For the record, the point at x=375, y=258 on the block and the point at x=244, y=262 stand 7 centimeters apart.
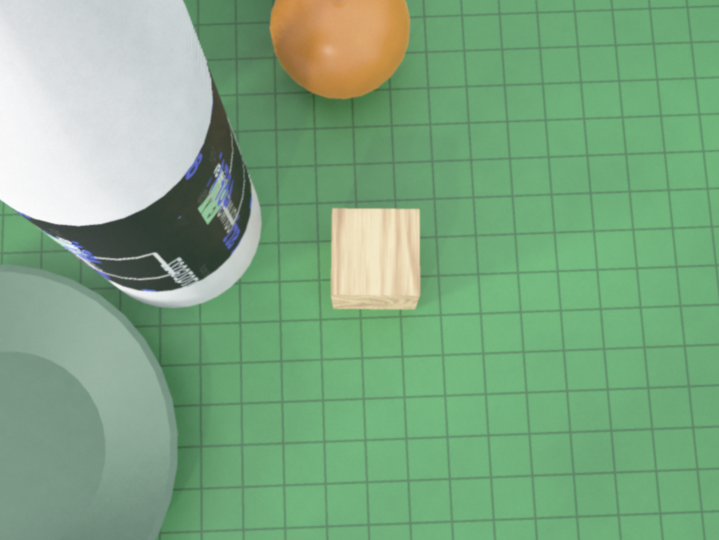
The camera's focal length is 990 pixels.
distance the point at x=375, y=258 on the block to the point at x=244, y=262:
7 centimeters
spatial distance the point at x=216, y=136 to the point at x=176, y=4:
7 centimeters
